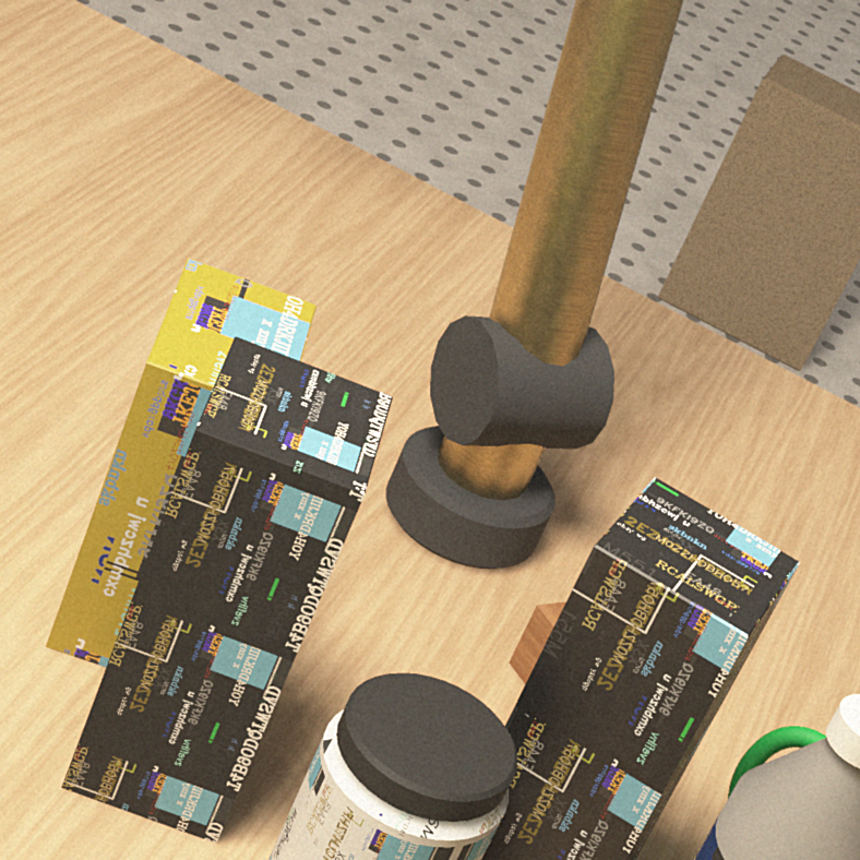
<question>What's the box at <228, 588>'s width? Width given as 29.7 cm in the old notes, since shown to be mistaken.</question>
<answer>6.8 cm.</answer>
